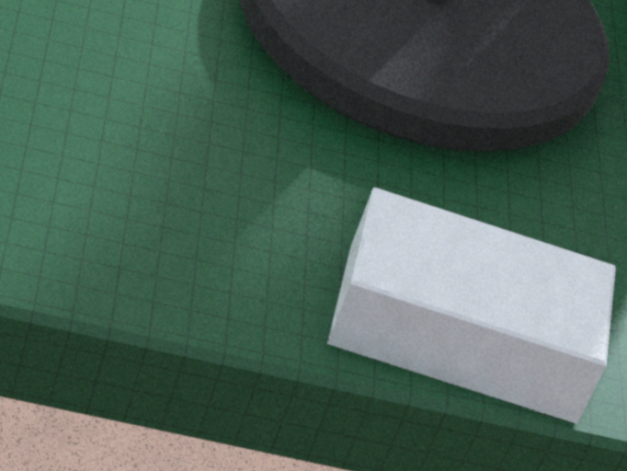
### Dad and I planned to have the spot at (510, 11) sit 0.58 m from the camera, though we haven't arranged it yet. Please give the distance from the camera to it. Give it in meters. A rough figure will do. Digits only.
0.65

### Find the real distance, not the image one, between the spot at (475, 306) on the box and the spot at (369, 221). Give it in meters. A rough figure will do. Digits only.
0.03

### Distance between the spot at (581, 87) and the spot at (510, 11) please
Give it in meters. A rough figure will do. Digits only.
0.03

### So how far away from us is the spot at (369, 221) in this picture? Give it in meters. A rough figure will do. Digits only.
0.55

